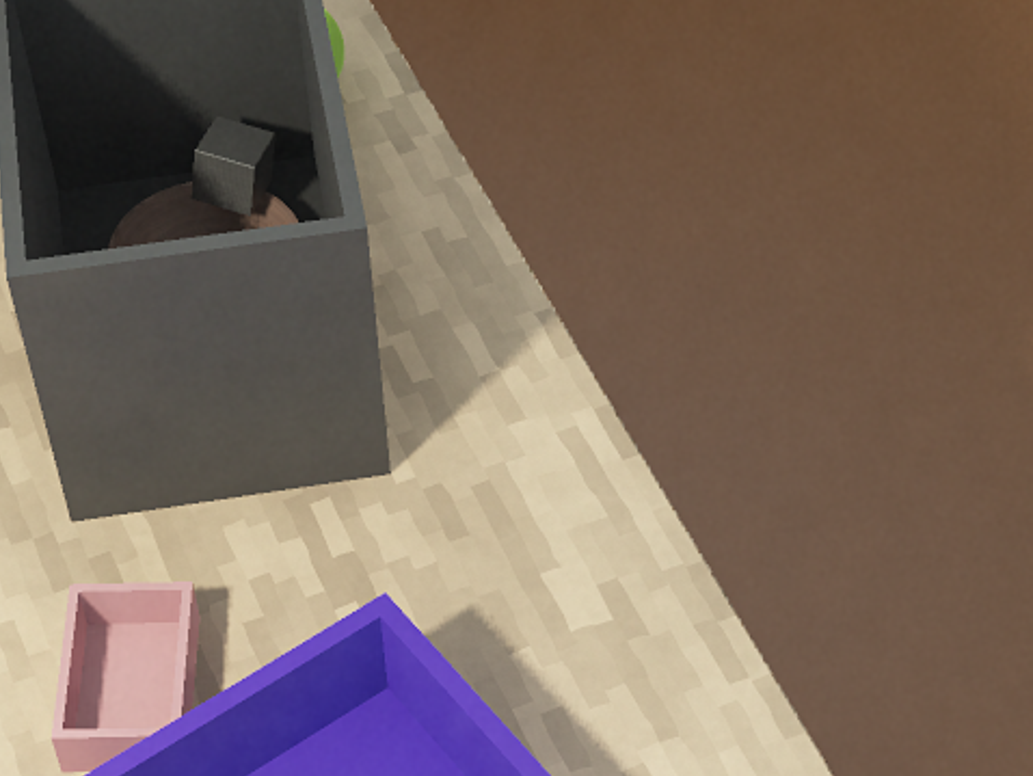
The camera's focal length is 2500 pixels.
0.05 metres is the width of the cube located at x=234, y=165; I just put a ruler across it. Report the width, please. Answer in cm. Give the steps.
Real size = 5.0 cm (given)
No estimate is needed, so the answer is 5.0 cm.
